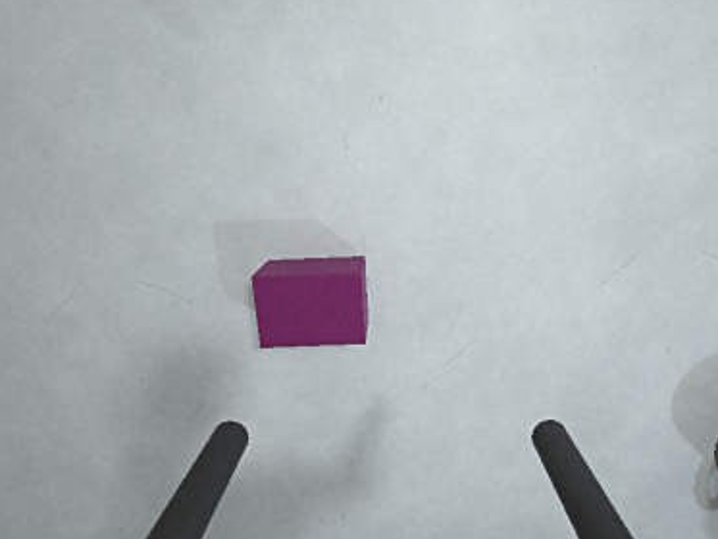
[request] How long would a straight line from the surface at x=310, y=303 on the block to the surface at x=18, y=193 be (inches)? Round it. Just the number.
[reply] 8
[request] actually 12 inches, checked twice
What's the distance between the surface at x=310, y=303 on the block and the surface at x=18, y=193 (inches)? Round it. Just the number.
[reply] 12
